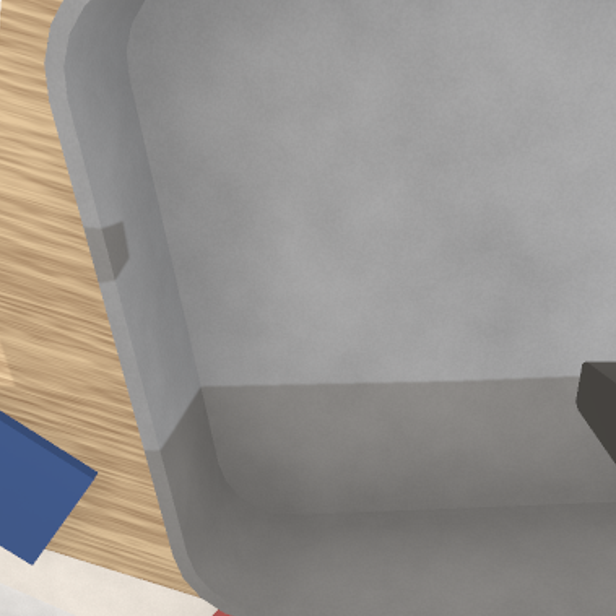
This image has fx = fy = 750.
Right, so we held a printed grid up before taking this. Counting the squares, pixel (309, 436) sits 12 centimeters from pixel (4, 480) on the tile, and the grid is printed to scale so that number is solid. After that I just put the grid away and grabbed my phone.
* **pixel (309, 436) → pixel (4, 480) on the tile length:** 12 centimeters
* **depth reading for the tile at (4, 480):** 27.9 centimeters
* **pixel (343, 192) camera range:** 22.4 centimeters
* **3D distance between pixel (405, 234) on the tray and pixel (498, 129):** 3.9 centimeters
